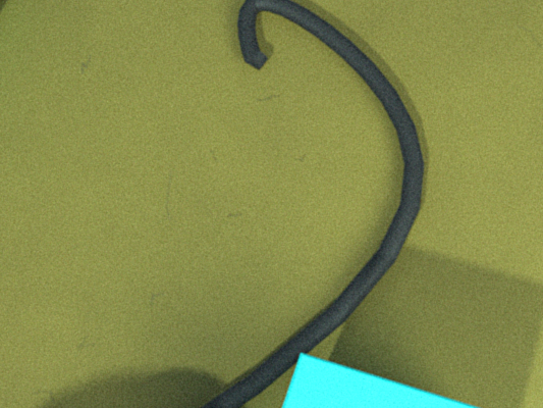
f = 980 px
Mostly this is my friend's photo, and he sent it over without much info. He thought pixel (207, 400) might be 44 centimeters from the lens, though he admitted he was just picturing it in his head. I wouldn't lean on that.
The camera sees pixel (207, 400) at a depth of 28 centimeters.
